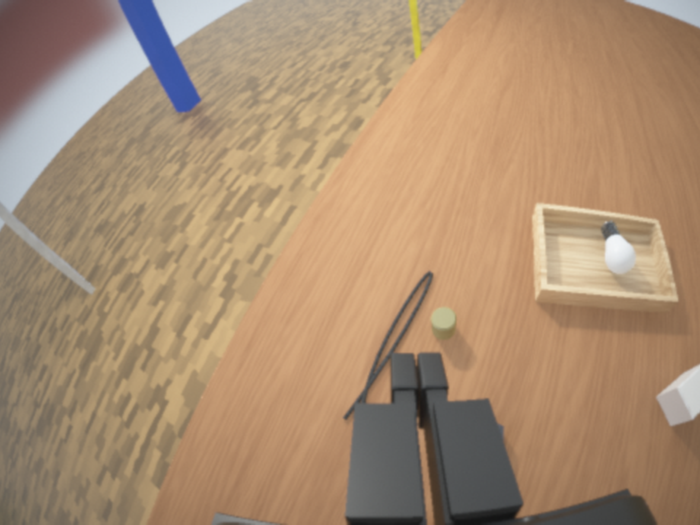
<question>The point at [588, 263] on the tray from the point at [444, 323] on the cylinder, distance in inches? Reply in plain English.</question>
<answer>Estimated: 6 inches.</answer>
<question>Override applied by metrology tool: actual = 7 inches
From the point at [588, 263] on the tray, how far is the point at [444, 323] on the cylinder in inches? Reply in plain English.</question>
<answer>Straight line: 7 inches.</answer>
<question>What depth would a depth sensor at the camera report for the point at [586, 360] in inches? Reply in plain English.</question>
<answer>It's 10 inches away.</answer>
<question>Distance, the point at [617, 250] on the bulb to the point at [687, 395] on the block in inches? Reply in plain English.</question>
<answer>It comes to 6 inches.</answer>
